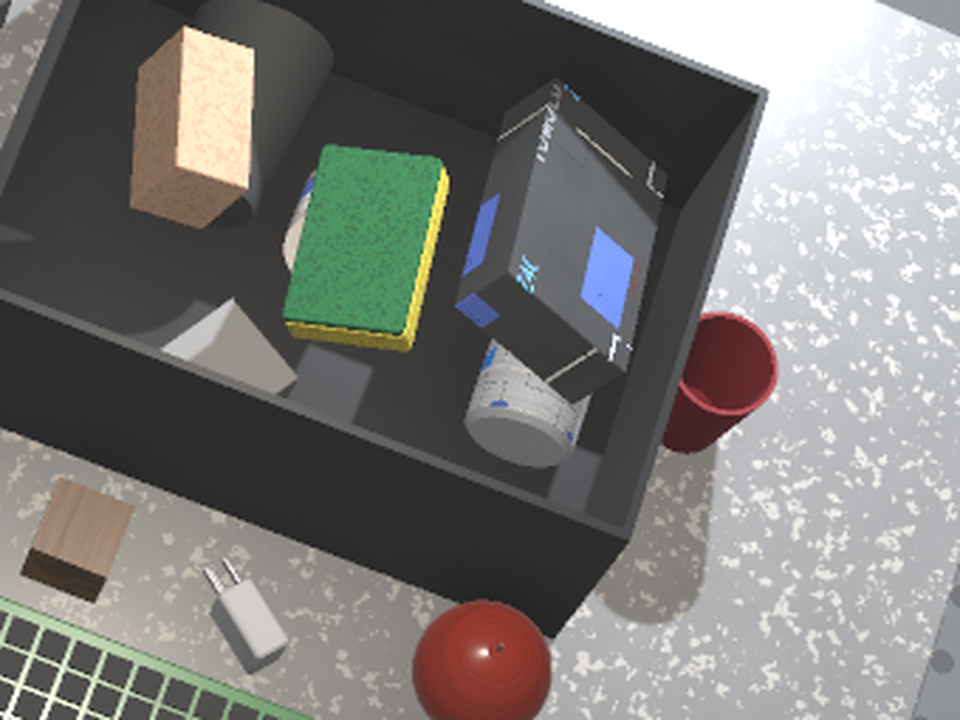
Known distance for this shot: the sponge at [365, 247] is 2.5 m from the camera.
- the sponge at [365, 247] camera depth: 2.5 m
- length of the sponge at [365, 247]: 0.11 m
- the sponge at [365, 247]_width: 0.08 m
